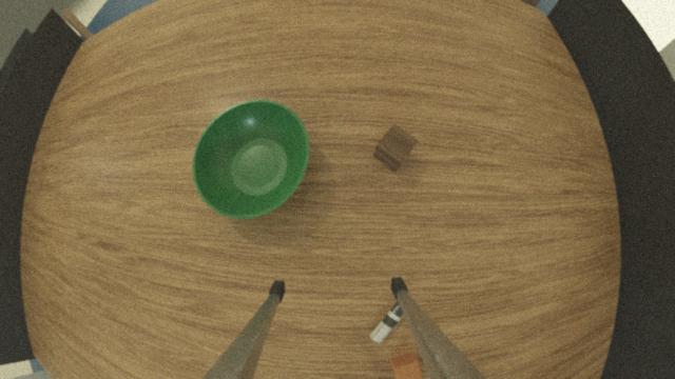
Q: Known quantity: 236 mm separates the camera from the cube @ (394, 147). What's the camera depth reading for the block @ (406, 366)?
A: Around 192 mm
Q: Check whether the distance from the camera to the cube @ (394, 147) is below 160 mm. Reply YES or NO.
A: NO
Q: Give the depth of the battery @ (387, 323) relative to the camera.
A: Around 214 mm
